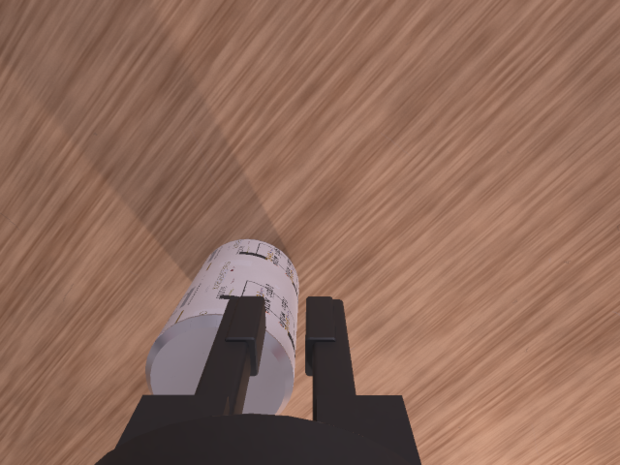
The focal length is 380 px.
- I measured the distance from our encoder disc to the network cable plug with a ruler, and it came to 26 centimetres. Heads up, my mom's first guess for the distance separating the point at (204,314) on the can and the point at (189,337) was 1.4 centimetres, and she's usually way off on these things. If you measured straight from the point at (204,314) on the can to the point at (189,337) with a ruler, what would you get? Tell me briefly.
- 1.3 centimetres
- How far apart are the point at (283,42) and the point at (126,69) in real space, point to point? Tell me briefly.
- They're about 10.1 centimetres apart.
